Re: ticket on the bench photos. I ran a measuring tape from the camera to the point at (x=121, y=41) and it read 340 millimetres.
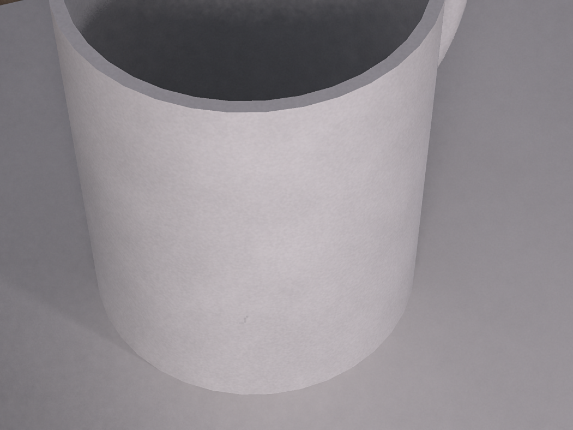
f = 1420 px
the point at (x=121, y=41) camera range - 340 millimetres
